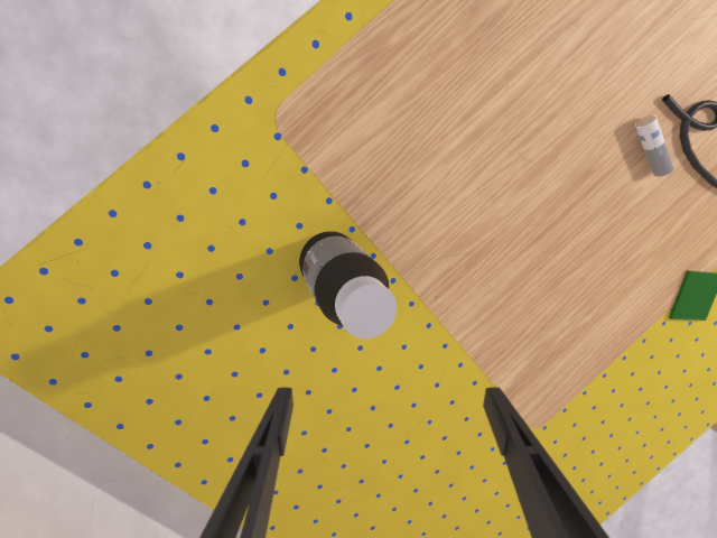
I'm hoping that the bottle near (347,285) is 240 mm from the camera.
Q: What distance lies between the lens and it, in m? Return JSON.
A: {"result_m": 0.221}
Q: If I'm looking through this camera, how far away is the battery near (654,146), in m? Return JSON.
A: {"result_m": 0.337}
